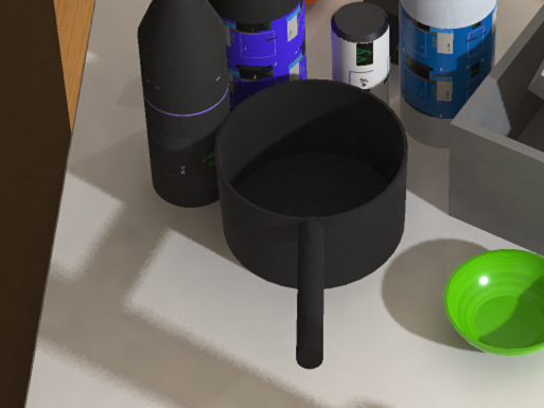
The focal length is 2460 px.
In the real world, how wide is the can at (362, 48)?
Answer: 0.05m
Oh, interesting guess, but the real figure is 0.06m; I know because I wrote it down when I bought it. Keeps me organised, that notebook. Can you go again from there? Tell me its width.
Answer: 0.06m
